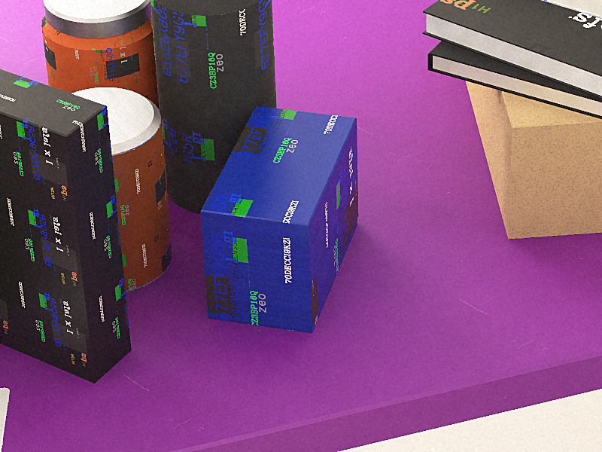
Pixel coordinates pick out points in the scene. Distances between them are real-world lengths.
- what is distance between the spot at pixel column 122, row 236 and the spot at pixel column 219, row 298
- 70 mm.
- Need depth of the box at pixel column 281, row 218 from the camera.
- 1211 mm.
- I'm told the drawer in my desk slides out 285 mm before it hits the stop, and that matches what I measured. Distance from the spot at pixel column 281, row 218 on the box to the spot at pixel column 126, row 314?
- 108 mm.
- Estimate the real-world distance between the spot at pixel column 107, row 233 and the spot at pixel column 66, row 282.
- 36 mm.
